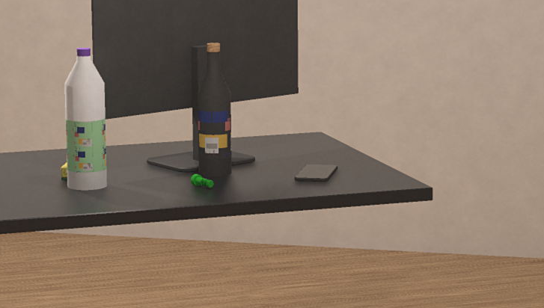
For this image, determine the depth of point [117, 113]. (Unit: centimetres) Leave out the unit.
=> 451
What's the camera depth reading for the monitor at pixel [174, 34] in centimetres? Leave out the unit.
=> 458
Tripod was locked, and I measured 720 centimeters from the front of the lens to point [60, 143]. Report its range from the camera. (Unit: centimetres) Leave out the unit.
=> 720
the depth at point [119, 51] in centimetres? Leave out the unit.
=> 451
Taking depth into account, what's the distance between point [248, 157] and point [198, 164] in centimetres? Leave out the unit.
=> 15
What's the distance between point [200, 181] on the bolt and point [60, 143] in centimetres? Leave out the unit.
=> 286
